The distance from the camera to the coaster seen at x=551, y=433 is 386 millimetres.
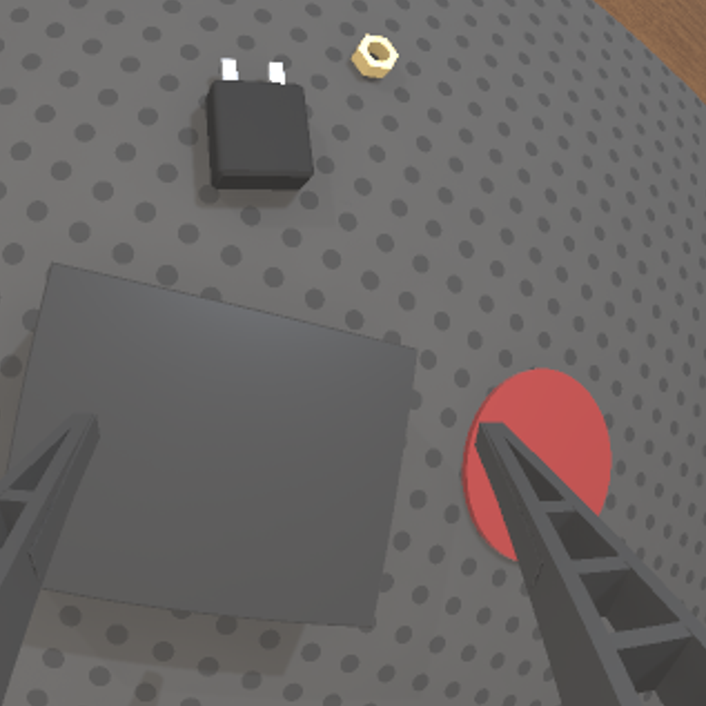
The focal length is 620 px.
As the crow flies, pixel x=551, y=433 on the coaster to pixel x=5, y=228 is 342 millimetres.
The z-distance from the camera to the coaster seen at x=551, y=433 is 386 millimetres.
